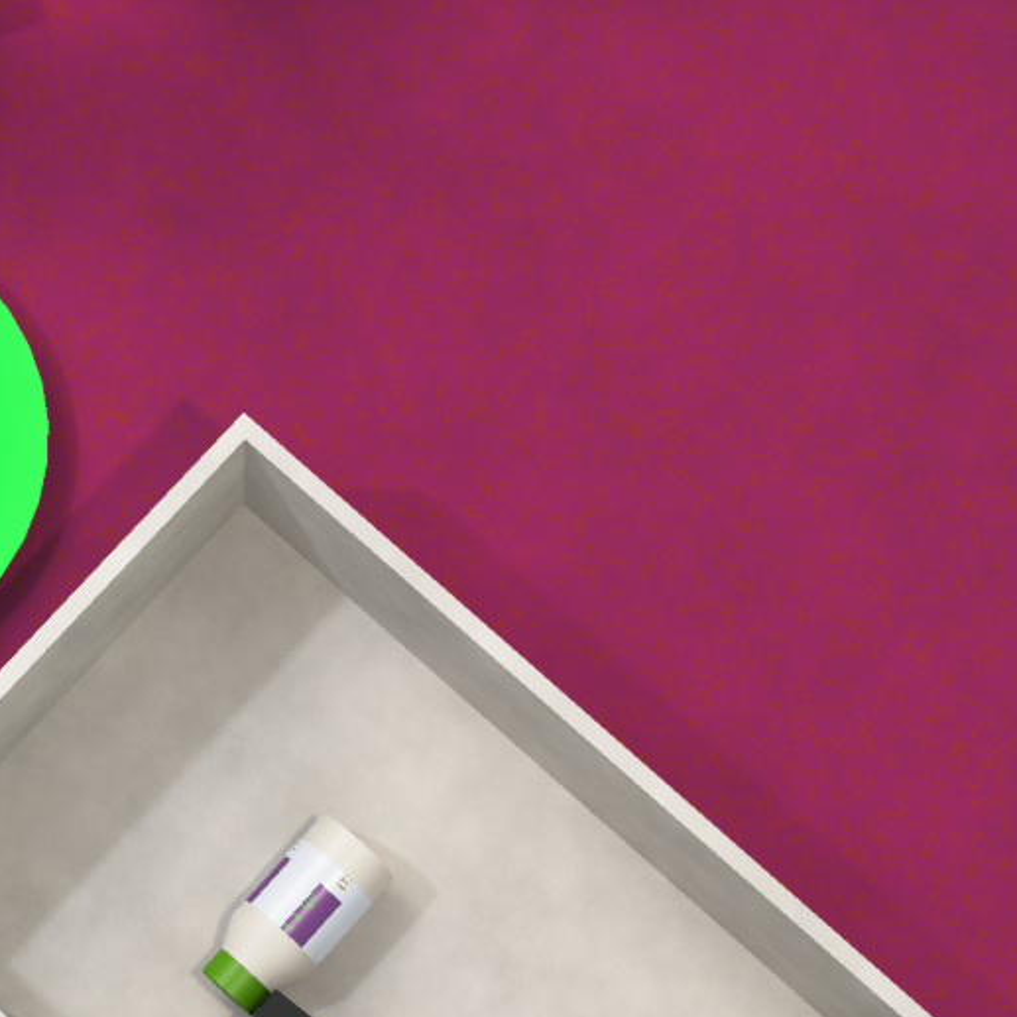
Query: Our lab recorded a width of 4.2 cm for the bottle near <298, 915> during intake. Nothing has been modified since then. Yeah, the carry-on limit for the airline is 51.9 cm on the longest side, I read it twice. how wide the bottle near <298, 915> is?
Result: 4.2 cm
